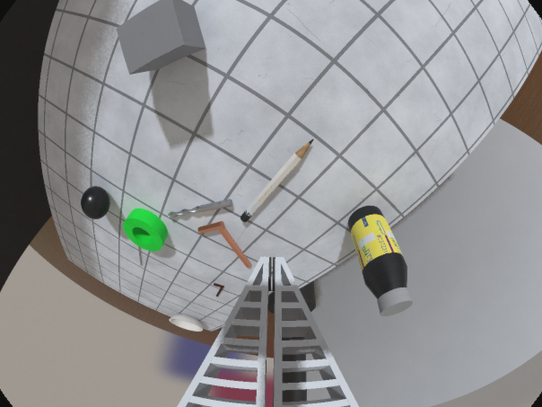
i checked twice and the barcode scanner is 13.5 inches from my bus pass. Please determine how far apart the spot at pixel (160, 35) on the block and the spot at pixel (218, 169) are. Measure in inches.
5.1 inches
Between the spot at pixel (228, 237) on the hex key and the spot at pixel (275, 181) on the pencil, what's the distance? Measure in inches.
3.8 inches
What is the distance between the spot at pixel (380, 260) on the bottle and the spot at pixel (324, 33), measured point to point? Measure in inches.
7.4 inches
